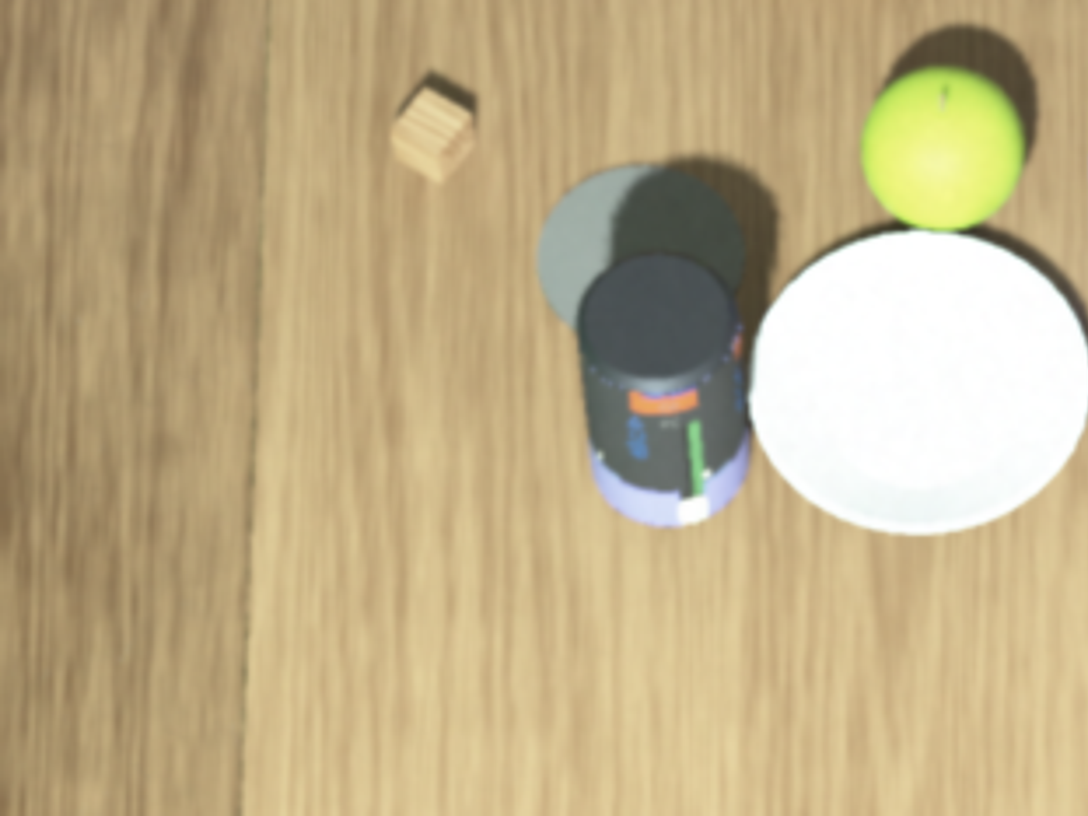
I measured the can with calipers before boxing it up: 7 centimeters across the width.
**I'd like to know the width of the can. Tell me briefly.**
You said it's 7 centimeters.

